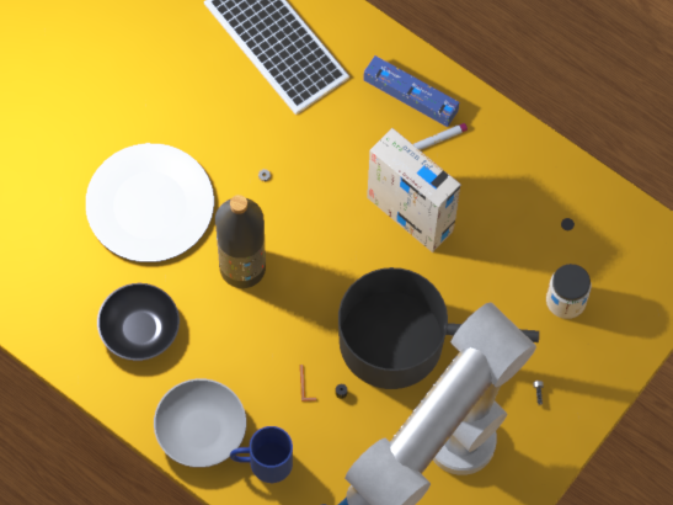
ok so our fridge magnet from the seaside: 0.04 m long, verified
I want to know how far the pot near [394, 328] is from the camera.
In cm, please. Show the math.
Actual span ≈ 21.5 cm
Edges: (344, 297), (438, 358)
Span in the image = √((438 − 344)² + (358 − 297)²) = 112 px
Focal length ≈ 2440 px
Depth = focal length × actual span / span in the image = 2440 × 21.5 / 112 = 468.4 cm
